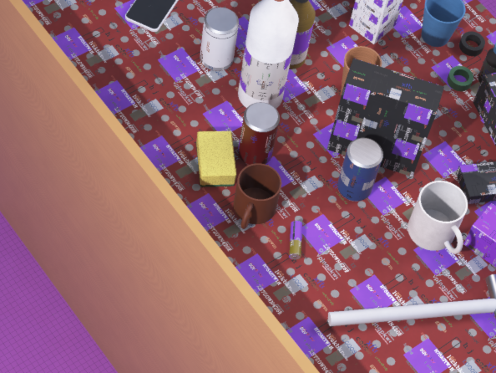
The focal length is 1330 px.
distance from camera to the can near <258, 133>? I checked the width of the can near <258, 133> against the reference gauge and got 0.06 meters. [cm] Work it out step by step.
Physical size ≈ 6.0 cm (as stated)
Endpoints: (241, 130), (276, 137)
Apparent size = √((276 − 241)² + (137 − 130)²) = 36 px
Distance from the camera = focal length × physical size / apparent size = 1330 × 6.0 / 36 = 221.7 cm
